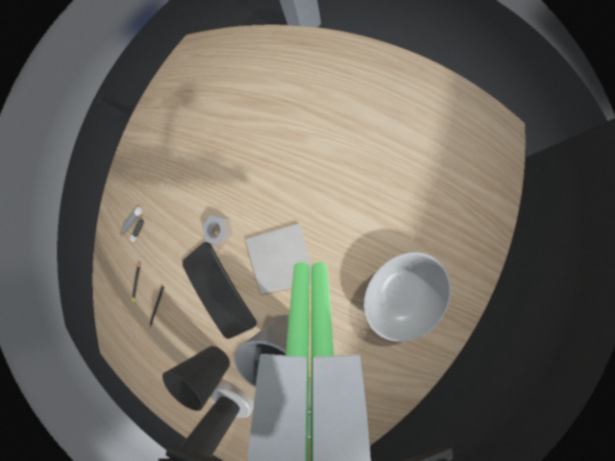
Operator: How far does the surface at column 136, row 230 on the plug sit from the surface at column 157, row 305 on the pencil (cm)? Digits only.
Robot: 15.9
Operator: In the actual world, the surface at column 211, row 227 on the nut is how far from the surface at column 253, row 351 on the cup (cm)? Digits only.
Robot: 18.6
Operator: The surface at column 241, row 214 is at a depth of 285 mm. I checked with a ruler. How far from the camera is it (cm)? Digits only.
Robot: 28.5
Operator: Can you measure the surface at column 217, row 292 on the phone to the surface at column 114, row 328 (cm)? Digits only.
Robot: 48.8
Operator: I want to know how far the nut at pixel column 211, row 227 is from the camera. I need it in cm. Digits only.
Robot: 28.4
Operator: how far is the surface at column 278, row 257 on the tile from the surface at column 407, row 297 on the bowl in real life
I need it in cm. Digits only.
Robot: 18.5
